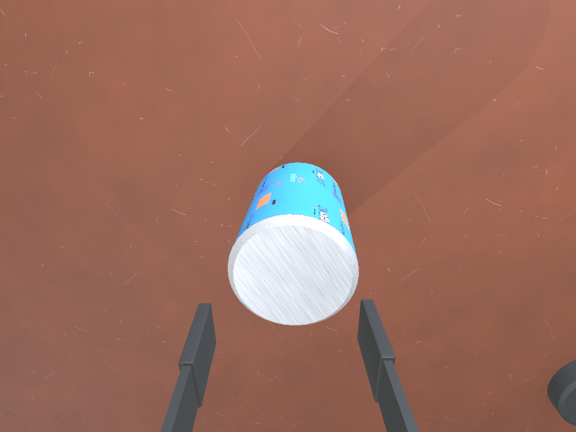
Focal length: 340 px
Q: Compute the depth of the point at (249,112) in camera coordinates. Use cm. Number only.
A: 25.8
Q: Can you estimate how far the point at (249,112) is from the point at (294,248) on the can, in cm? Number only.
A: 13
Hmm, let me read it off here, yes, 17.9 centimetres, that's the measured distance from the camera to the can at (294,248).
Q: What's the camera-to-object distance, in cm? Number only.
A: 17.9
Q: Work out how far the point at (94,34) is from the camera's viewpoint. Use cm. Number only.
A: 24.3
